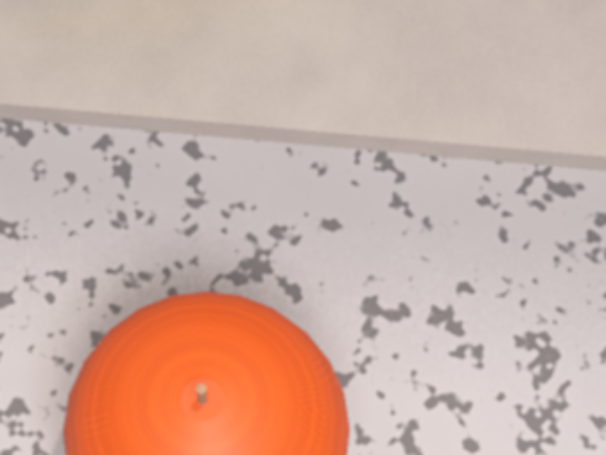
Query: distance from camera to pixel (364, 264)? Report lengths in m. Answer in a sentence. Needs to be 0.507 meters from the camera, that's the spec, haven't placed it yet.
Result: The depth is 0.601 meters.
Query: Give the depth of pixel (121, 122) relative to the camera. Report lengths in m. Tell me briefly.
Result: Looks like 0.61 meters.
